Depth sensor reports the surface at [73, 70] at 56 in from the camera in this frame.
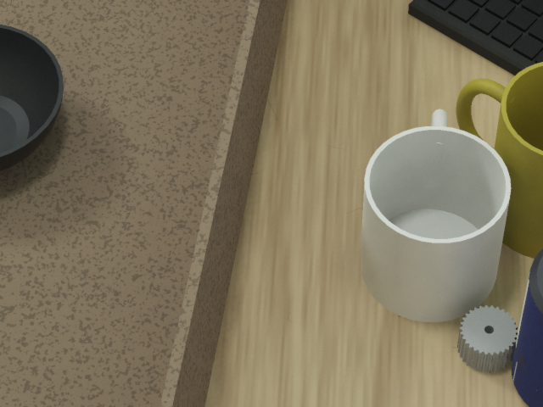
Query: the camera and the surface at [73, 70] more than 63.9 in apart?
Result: no
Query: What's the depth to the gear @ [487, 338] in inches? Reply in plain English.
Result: In camera coordinates, the gear @ [487, 338] has a depth of 48.6 in.
